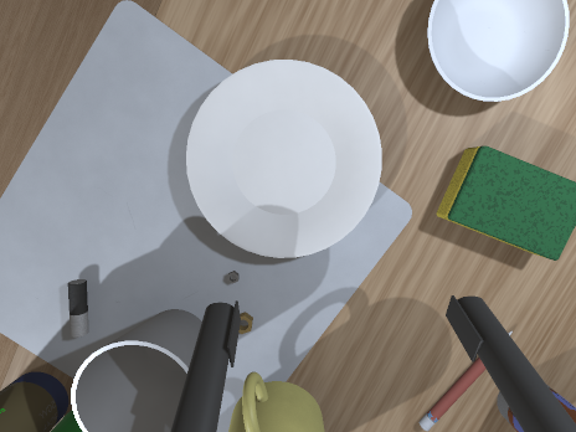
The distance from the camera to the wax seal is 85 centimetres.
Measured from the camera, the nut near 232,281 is 28.5 centimetres away.
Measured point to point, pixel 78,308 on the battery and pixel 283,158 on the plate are 22.7 centimetres apart.
